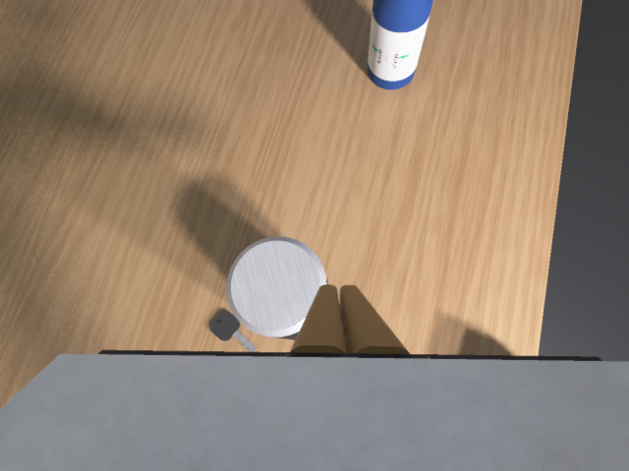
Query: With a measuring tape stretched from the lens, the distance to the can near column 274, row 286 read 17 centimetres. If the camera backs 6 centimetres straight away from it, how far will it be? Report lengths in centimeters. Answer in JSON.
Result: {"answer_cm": 23}
